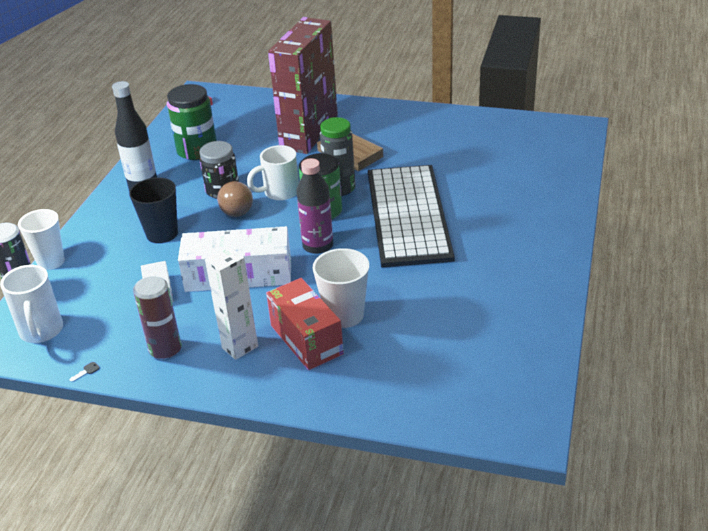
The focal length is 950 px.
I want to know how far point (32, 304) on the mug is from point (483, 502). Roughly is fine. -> About 4 feet, straight-line.
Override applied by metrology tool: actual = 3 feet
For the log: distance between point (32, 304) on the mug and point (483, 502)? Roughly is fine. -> I'll go with the given 3 feet.
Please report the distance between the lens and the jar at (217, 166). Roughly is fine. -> It's 5 feet away.
